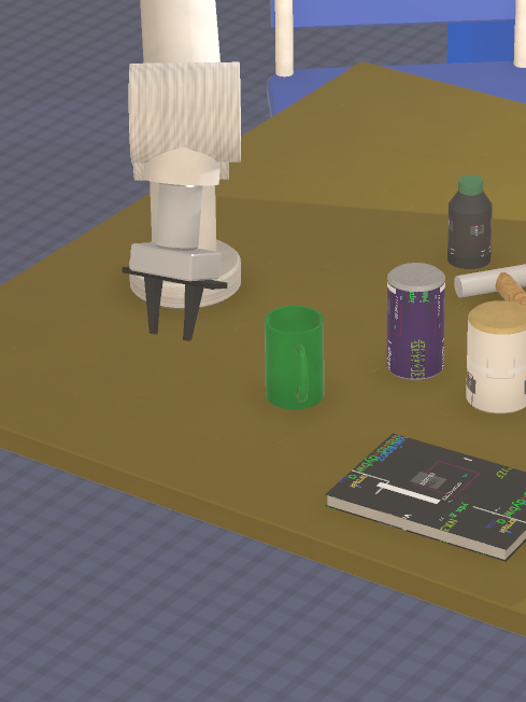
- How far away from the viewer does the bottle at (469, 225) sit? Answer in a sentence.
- The bottle at (469, 225) sits about 365 centimeters away.
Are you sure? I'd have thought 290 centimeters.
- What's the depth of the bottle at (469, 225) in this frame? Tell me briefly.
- Close to 365 centimeters.
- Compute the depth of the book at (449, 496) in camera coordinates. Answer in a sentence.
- The camera is 319 centimeters from the book at (449, 496).
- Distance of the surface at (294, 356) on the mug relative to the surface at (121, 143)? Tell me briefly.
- Looks like 233 centimeters.
